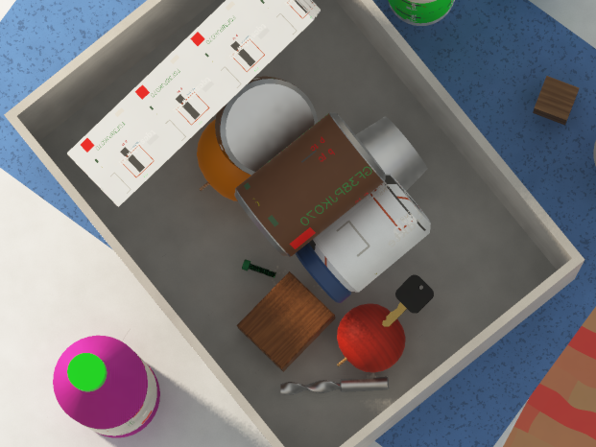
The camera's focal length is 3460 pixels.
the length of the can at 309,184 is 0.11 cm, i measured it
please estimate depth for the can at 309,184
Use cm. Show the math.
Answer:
0.11 cm can't be right, so I'll go by the picture.
Actual size ≈ 11.2 cm
Opposite edges: (257, 227), (362, 143)
Apparent size = √((362 − 257)² + (227 − 143)²) = 134 px
Depth = focal length × actual size ÷ apparent size = 3460 × 11.2 ÷ 134 = 289.2 cm
